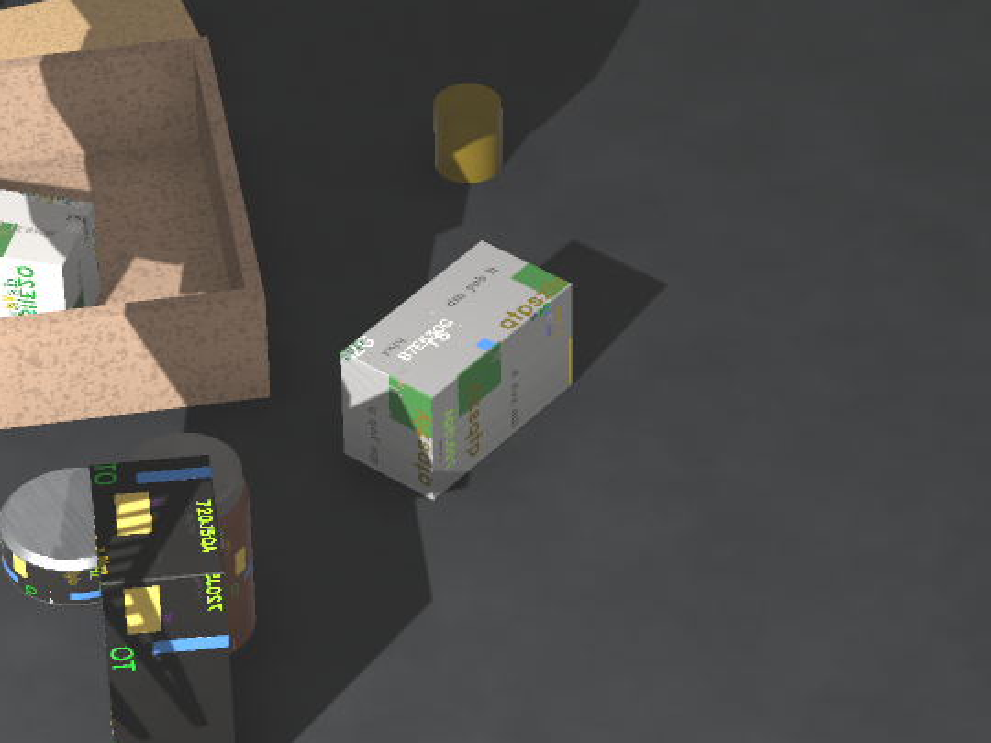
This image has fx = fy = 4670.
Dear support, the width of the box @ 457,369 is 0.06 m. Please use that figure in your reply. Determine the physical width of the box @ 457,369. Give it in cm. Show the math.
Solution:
Physical size = 6.0 cm, as given
So the width is 6.0 cm.
